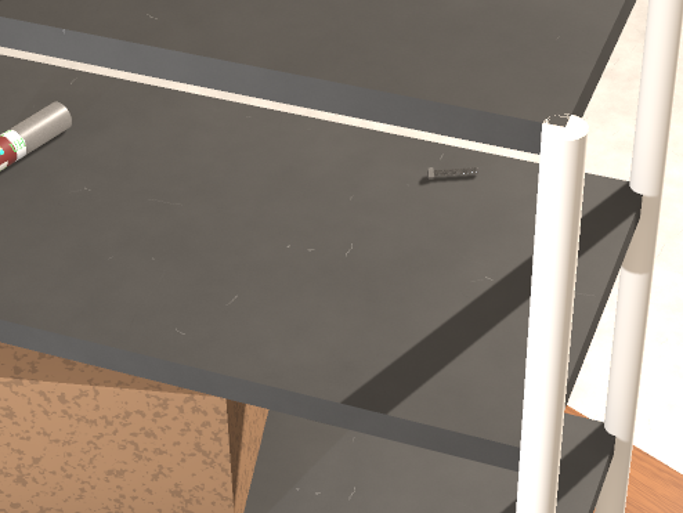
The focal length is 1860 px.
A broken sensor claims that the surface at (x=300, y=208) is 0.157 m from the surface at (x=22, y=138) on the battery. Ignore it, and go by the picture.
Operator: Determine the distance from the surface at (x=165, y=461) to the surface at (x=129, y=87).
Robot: 0.191 m
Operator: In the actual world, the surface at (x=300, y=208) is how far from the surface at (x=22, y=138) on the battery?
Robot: 0.138 m
